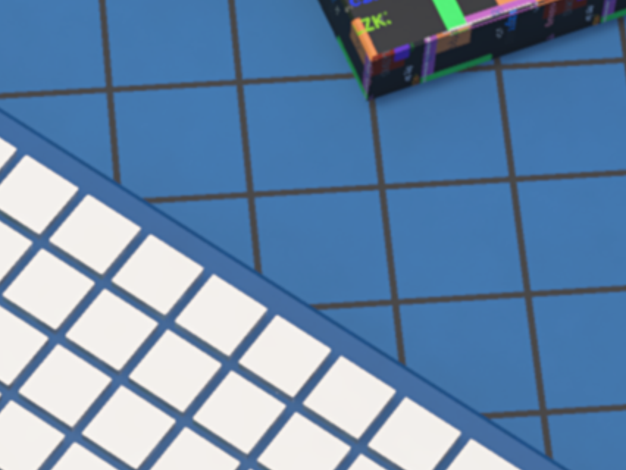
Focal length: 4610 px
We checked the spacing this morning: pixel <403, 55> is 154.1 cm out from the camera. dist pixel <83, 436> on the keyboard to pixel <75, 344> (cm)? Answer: 3.3 cm
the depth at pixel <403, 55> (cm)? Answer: 154.1 cm
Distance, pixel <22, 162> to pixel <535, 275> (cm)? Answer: 17.4 cm
